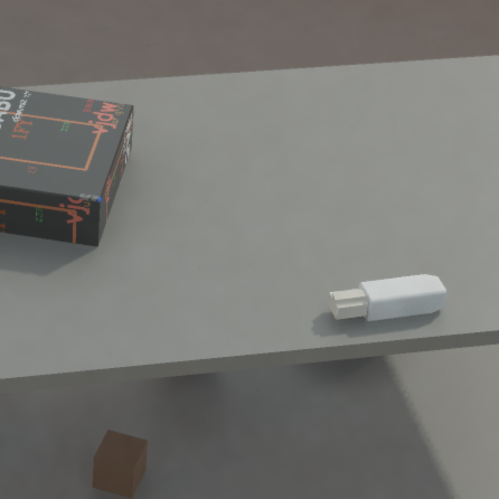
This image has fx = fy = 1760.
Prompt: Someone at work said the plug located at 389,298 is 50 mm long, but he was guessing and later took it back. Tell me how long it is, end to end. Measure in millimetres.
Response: About 54 mm, I think.

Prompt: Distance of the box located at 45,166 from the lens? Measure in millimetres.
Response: About 838 mm.

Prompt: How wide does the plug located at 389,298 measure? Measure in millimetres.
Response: The plug located at 389,298: about 17 mm.

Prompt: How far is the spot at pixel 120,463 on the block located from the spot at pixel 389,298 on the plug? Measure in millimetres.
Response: About 170 mm.

